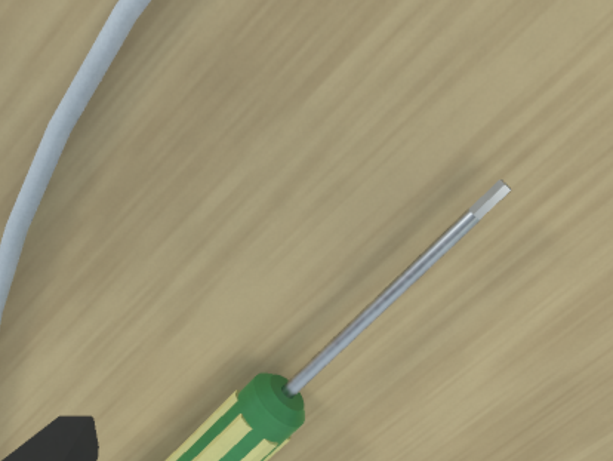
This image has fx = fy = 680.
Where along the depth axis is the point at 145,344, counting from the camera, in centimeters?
18.7 centimeters
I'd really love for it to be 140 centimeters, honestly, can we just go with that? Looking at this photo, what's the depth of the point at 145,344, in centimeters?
18.7 centimeters
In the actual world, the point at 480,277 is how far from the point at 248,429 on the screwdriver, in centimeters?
7.3 centimeters
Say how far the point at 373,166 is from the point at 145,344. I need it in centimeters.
8 centimeters
